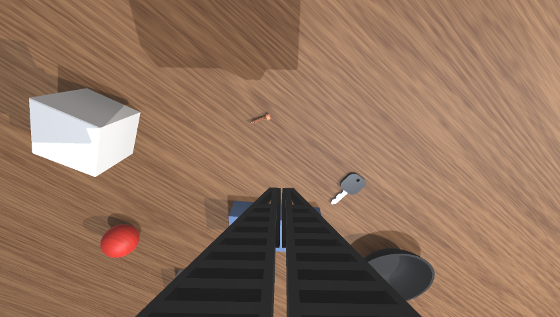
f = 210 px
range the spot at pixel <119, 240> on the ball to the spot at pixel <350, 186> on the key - 28 cm
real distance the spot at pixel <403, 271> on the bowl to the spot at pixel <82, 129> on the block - 39.5 cm
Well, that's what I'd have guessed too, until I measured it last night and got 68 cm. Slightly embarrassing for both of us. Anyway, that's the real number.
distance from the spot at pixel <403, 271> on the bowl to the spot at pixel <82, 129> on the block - 68 cm
